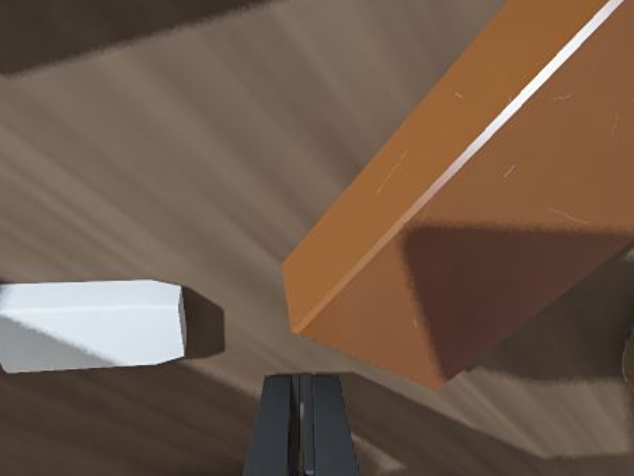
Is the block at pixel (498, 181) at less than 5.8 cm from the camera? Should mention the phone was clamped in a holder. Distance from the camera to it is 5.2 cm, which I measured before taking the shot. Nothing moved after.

yes

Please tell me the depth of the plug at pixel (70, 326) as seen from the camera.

approximately 6.8 cm

